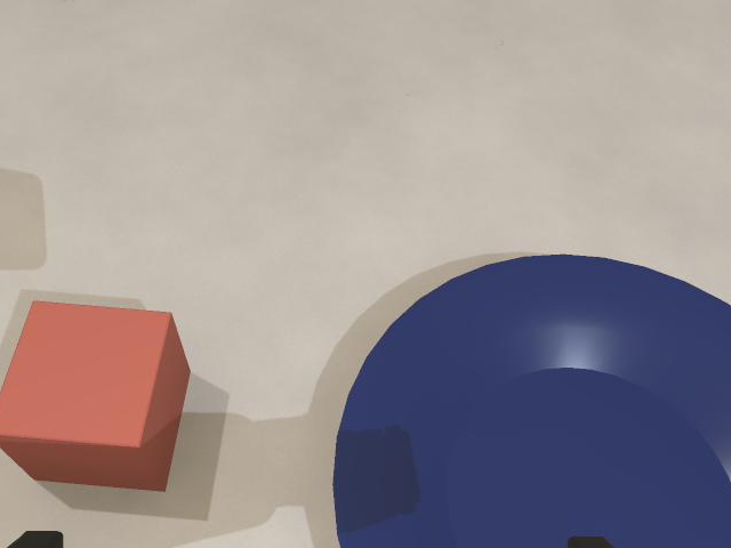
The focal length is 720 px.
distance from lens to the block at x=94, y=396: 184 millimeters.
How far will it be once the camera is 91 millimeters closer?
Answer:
93 millimeters
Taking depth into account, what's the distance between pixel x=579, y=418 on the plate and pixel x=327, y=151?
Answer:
~137 millimeters
